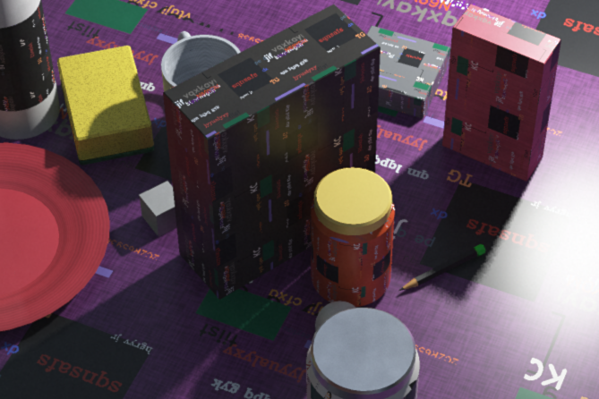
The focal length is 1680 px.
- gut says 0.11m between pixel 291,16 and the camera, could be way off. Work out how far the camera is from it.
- roughly 1.75m
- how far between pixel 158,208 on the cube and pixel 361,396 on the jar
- roughly 0.34m
